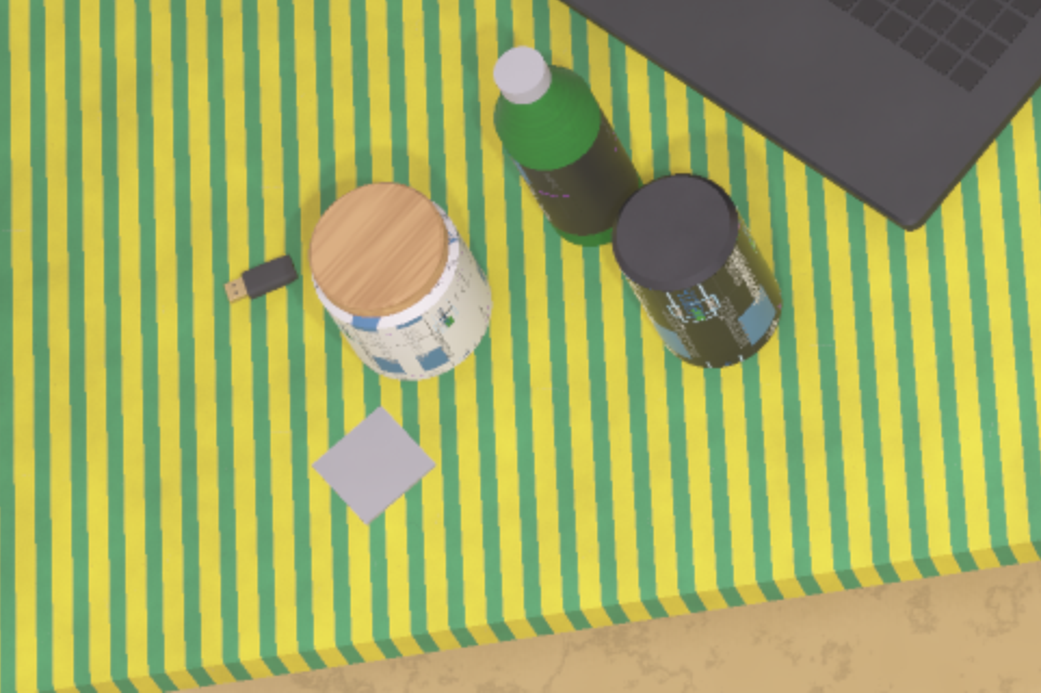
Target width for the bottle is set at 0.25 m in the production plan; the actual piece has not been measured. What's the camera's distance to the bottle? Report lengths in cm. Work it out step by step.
Physical size ≈ 5.7 cm
Edge pixels: (518, 170), (604, 119)
Apparent size = sqrt((604 - 518)^2 + (170 - 119)^2) = 100 px
Focal length ≈ 7580 px
Distance from the camera = focal length * physical size / apparent size = 7580 * 5.7 / 100 = 432.1 cm
